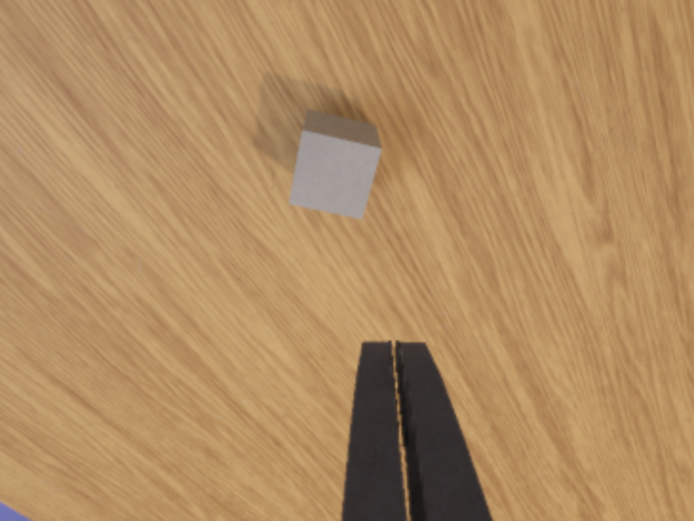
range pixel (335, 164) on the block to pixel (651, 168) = 19.1 centimeters
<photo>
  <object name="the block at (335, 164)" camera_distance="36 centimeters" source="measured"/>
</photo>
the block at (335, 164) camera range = 36 centimeters
